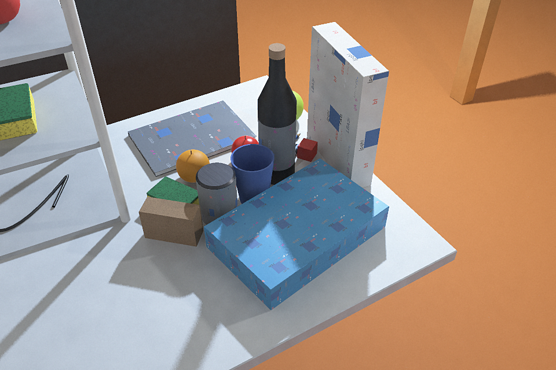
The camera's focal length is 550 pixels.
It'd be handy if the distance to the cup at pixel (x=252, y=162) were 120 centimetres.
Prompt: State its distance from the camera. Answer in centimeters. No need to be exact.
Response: 111

